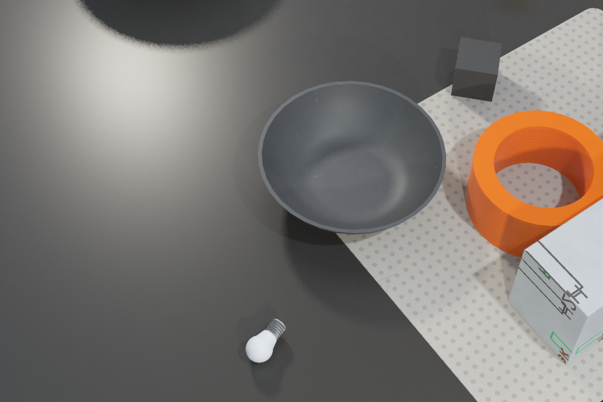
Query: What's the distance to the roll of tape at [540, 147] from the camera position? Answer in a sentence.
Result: In camera coordinates, the roll of tape at [540, 147] has a depth of 36.6 inches.
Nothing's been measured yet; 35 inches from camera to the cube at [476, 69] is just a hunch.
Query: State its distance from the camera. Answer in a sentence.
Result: The distance between the lens and the cube at [476, 69] is 37.6 inches.
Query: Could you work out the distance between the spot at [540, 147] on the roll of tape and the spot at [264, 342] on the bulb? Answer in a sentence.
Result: The spot at [540, 147] on the roll of tape and the spot at [264, 342] on the bulb are 10.8 inches apart.
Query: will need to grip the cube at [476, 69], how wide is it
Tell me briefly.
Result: For the cube at [476, 69], the width is 1.3 inches.
